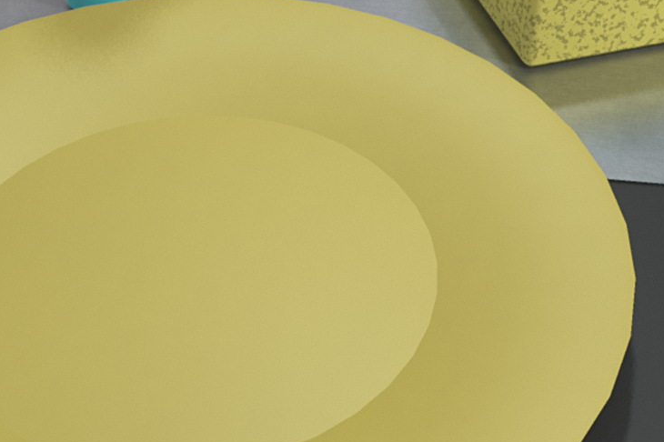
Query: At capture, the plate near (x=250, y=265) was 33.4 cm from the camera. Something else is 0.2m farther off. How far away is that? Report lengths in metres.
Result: 0.534m
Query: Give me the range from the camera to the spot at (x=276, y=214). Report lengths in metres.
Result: About 0.349m
